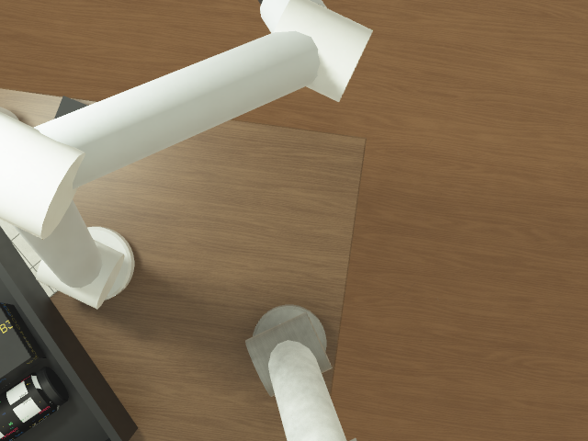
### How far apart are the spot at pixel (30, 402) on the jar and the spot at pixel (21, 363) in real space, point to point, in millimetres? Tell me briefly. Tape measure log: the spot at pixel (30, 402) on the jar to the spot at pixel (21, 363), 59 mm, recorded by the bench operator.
That's given as 59 mm.

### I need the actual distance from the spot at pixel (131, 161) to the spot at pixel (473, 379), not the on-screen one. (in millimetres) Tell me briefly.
It comes to 1692 mm.

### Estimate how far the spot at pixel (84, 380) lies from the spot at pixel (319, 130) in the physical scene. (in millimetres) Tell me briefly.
Straight line: 1179 mm.

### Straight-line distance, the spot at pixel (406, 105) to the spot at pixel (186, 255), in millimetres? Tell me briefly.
I get 1077 mm.

